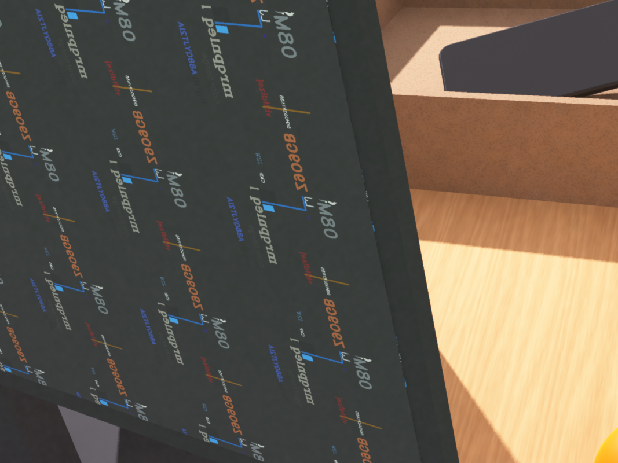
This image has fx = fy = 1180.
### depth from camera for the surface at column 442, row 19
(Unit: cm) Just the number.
105.1

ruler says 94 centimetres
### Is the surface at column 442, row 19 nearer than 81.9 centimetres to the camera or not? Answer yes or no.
no

